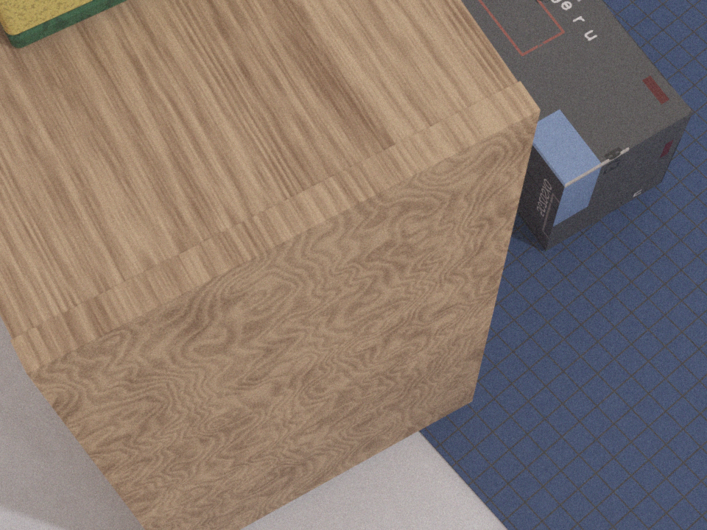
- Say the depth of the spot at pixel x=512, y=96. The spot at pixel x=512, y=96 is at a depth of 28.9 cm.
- It's 28.9 cm away.
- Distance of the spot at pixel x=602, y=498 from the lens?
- That's 47 cm.
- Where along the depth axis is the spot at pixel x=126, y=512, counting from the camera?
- 47.2 cm.
